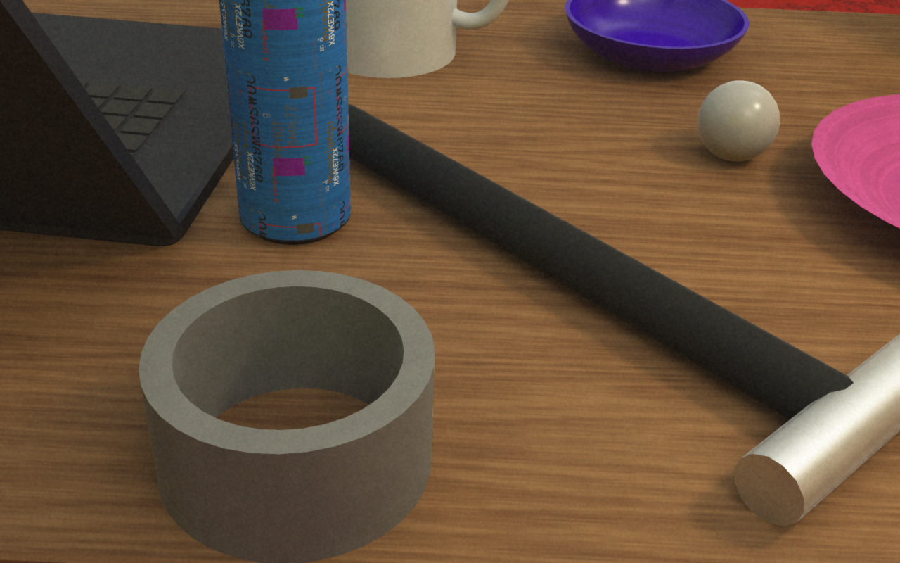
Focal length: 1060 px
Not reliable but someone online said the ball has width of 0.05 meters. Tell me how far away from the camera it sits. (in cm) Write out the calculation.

True span ~ 4.1 cm
Edge pixels: (697, 121), (779, 121)
Apparent span = 779 - 697 = 82 px
Distance from the camera = focal length * true span / apparent span = 1060 * 4.1 / 82 = 53.0 cm
